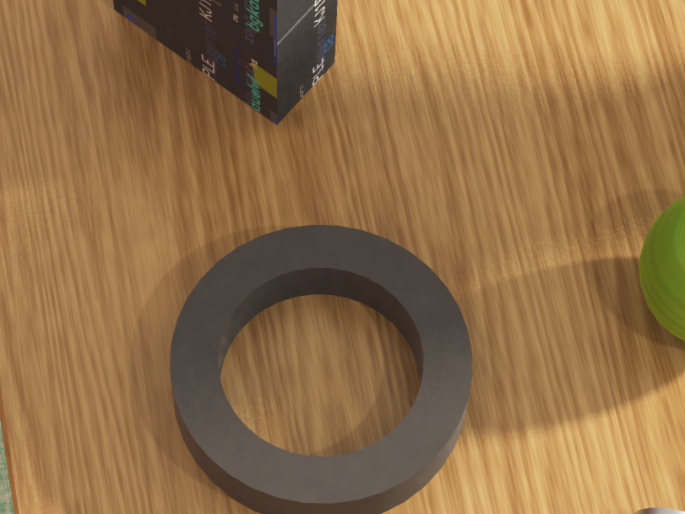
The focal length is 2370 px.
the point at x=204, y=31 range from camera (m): 0.924
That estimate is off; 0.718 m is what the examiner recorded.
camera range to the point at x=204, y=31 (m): 0.718
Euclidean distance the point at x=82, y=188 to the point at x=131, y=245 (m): 0.025
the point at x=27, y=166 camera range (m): 0.727
